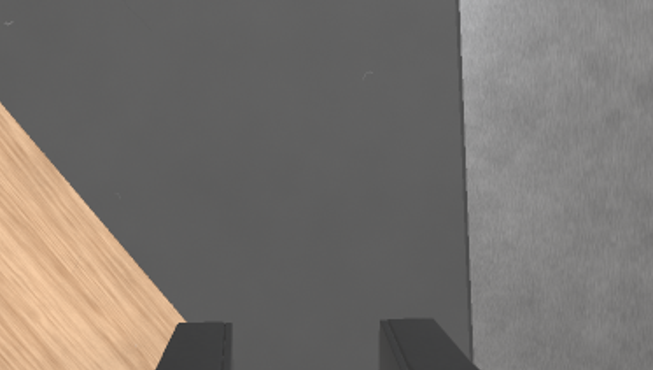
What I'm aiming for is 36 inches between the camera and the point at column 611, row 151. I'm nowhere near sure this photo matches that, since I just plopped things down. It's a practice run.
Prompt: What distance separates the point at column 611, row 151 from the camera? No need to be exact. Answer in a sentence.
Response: The point at column 611, row 151 sits 38 inches from the camera.

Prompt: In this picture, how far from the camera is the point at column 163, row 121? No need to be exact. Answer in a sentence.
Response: Seen from the camera, the point at column 163, row 121 lies at a depth of 10 inches.

